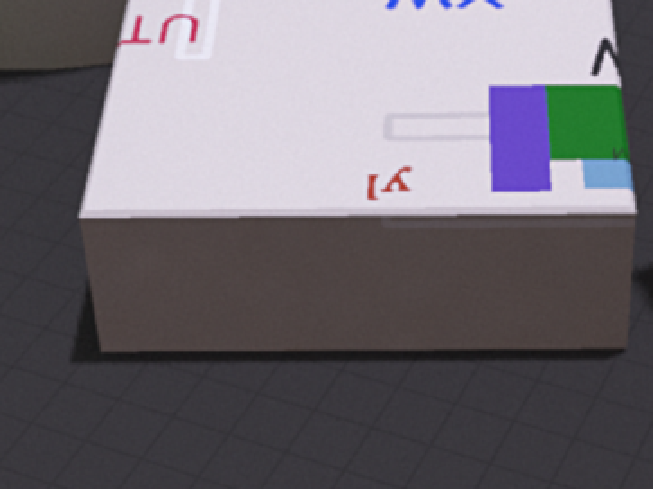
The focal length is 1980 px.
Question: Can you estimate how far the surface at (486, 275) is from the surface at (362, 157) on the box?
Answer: 0.027 m

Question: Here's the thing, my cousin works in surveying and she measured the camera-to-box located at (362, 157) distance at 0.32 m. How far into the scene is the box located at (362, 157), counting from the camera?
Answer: 0.32 m

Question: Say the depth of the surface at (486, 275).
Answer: 0.317 m

